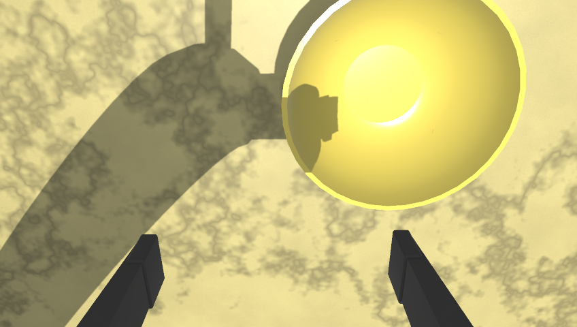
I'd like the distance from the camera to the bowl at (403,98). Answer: roughly 26 cm
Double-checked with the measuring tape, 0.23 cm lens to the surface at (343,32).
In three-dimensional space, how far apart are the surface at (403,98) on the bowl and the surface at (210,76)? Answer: roughly 13 cm
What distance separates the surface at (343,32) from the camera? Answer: Roughly 23 cm. The 0.23 cm figure must have the wrong number or unit.
